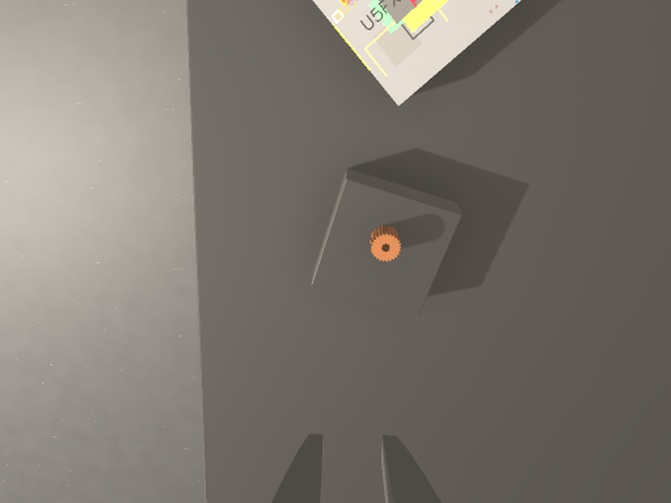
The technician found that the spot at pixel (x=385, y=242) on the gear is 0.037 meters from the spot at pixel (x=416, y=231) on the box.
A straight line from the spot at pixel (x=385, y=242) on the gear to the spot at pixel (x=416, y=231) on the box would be 0.037 meters long.
